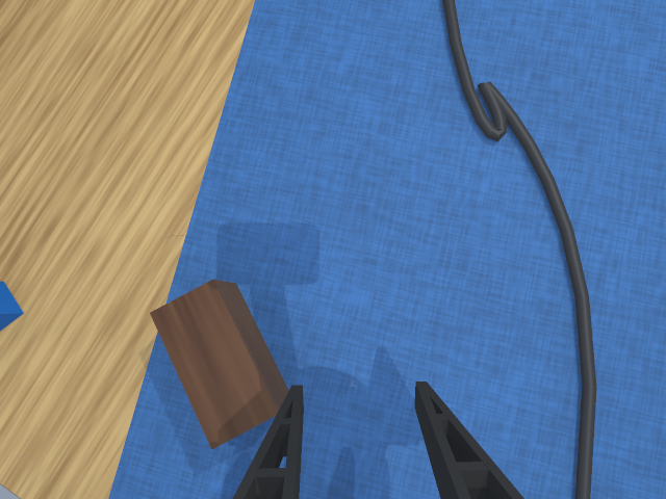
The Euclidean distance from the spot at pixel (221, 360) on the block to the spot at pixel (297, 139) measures 11.3 cm.
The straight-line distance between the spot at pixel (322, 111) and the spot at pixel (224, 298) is 10.7 cm.
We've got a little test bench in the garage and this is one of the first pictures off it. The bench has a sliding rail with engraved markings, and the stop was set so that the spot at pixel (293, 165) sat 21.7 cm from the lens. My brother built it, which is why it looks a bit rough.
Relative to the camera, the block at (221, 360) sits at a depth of 17.4 cm.
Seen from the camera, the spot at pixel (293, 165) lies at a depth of 21.7 cm.
